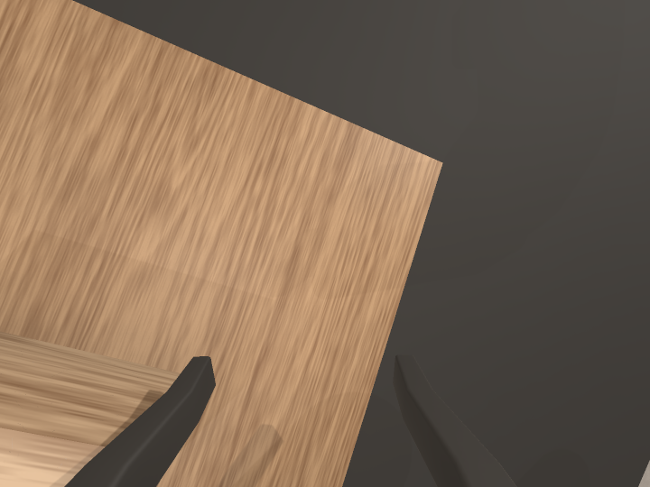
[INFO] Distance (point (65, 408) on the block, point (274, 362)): 4 in
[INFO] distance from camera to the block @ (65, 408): 4 in
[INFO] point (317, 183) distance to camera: 7 in
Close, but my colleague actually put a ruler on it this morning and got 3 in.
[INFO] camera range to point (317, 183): 3 in
